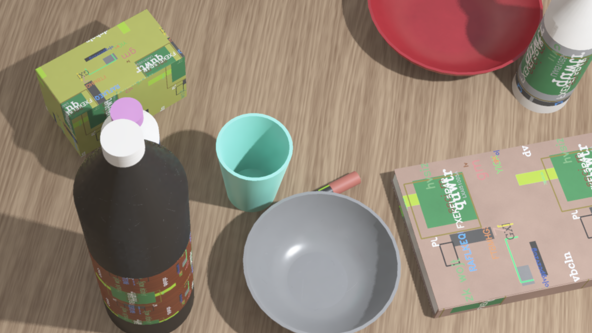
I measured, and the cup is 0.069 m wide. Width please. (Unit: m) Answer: 0.069
